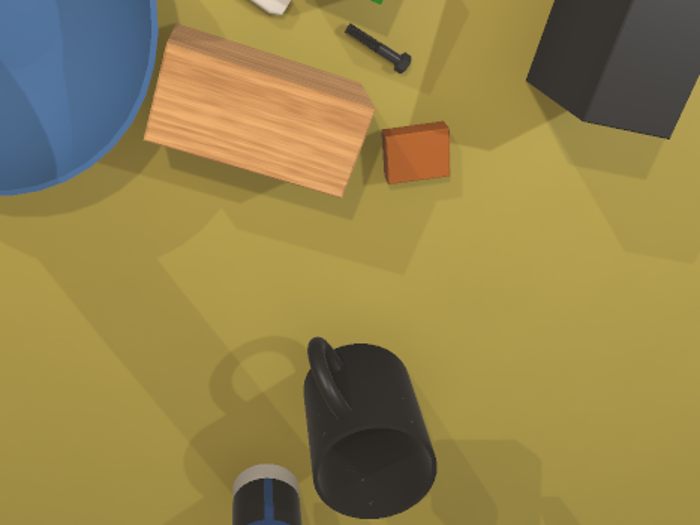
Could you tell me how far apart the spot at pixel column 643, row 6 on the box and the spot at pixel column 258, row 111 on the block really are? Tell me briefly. roughly 17.5 centimeters
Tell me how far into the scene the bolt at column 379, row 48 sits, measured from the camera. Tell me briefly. I'd say 41.3 centimeters.
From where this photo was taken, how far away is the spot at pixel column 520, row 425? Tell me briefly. Looks like 55 centimeters.
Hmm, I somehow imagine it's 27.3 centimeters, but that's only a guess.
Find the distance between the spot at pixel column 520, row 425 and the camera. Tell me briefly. It's roughly 55 centimeters from the lens.
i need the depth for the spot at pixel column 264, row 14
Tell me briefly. That's 40.4 centimeters.
